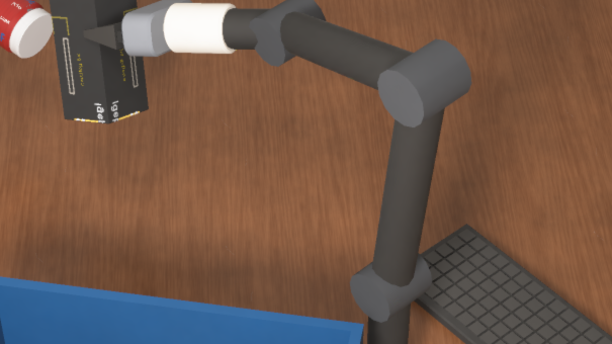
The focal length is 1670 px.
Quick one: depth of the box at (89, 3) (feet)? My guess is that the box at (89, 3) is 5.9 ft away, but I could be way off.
~6.3 ft
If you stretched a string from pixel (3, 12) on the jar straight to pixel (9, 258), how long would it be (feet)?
~1 ft
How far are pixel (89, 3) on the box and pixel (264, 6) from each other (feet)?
~1.6 ft
